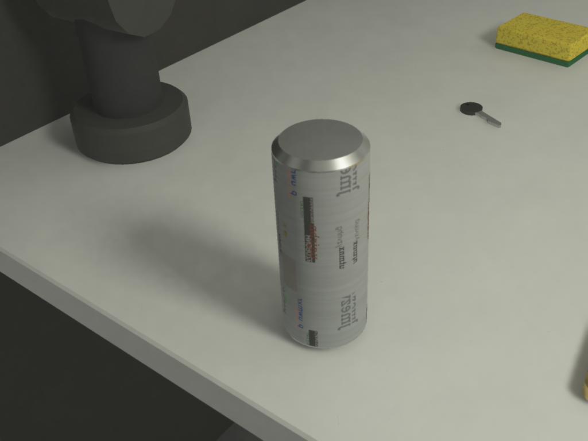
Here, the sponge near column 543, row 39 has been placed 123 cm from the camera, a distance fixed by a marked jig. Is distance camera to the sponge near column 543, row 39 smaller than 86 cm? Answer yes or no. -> No
